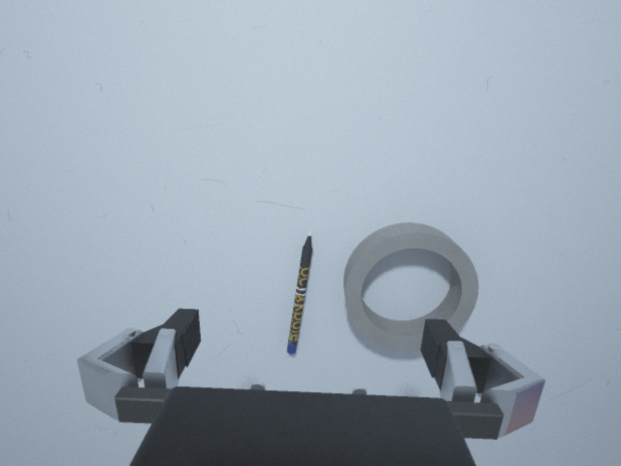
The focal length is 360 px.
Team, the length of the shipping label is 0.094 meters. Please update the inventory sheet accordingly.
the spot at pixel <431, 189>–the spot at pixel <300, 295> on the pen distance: 0.133 meters.
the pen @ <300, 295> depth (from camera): 0.293 meters.
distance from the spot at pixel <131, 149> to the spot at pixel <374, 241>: 0.195 meters.
